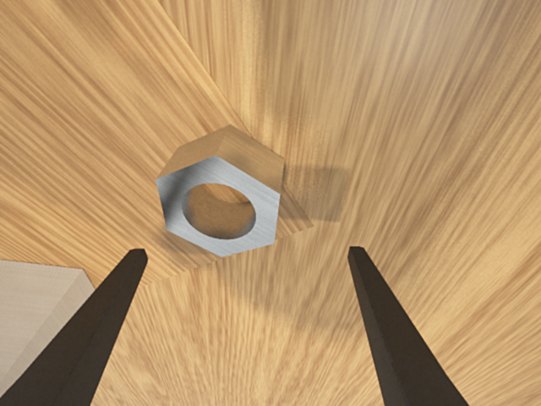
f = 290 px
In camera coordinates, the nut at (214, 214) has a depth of 11.2 cm.
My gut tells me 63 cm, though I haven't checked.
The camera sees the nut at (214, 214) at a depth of 11.2 cm.
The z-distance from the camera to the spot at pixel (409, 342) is 7.1 cm.
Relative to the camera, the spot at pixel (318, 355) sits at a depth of 20.2 cm.
